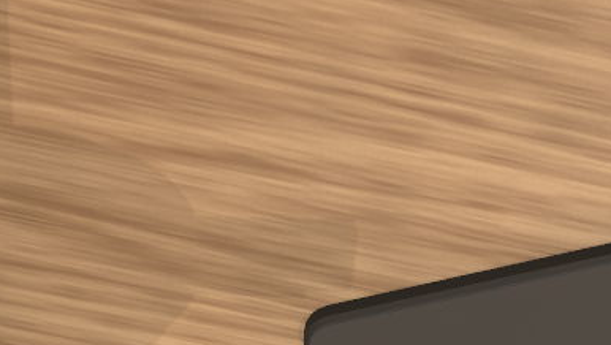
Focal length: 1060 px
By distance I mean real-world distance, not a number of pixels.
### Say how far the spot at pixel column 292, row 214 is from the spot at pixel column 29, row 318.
About 9 centimetres.

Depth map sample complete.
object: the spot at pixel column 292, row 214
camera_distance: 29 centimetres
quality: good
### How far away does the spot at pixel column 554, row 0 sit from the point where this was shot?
The depth is 26 centimetres.

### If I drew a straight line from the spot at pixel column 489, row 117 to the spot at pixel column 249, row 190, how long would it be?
7 centimetres

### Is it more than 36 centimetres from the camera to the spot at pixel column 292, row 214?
no

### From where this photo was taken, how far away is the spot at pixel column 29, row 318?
It's 31 centimetres away.

